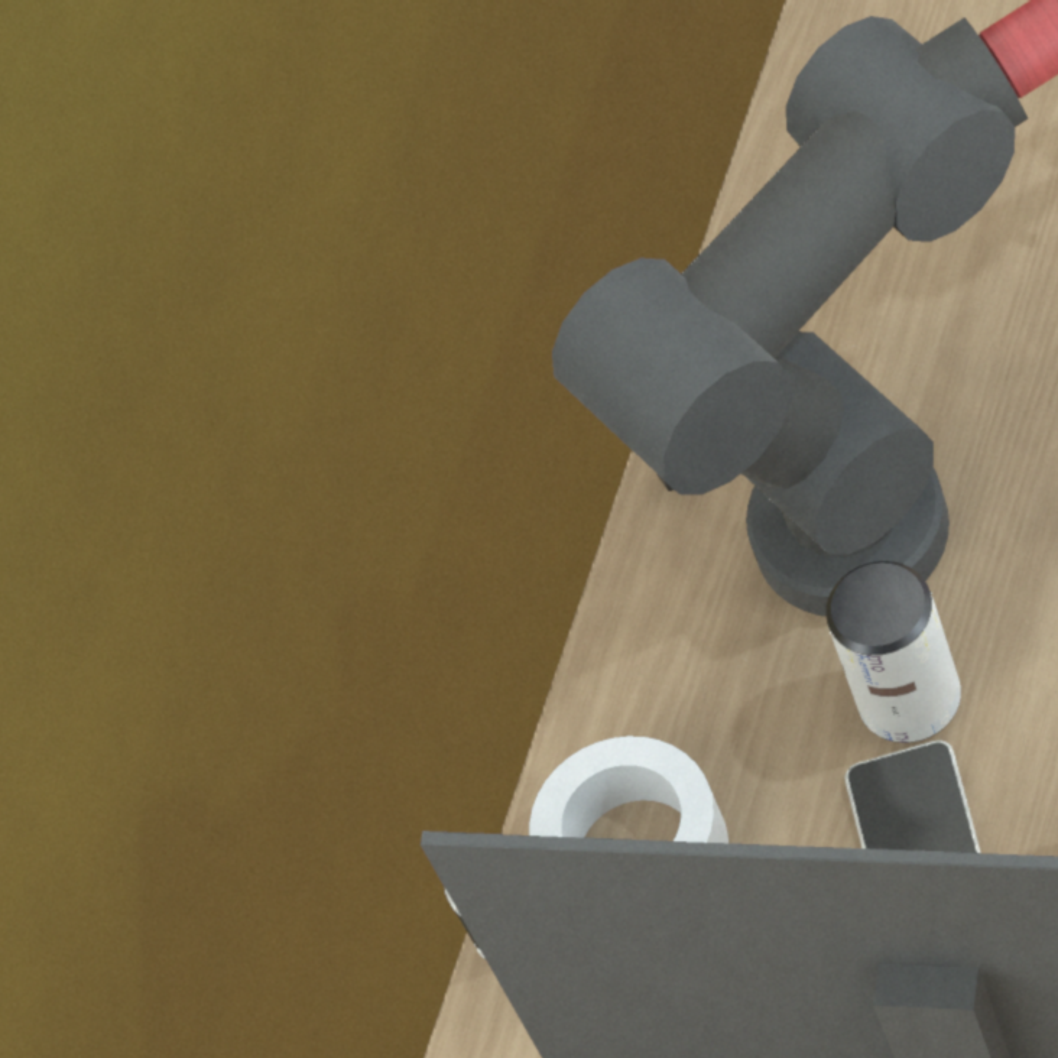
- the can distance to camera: 2.74 metres
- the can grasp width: 0.06 metres
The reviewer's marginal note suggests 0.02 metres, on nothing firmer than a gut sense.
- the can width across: 0.06 metres
